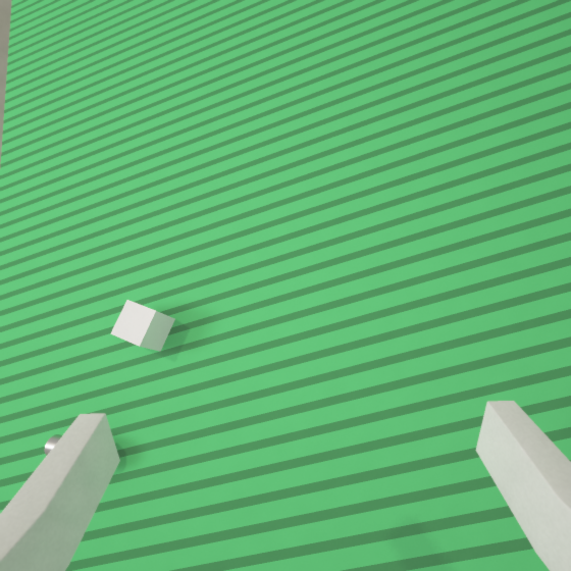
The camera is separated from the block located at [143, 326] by 25.7 centimetres.
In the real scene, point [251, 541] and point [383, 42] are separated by 39.5 centimetres, point to point.
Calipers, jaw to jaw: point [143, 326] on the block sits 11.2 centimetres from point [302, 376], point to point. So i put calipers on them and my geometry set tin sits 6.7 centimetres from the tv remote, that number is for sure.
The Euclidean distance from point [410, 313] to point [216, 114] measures 23.9 centimetres.
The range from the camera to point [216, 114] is 32.4 centimetres.
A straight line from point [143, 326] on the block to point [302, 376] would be 11.2 centimetres long.
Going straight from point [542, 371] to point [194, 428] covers 21.5 centimetres.
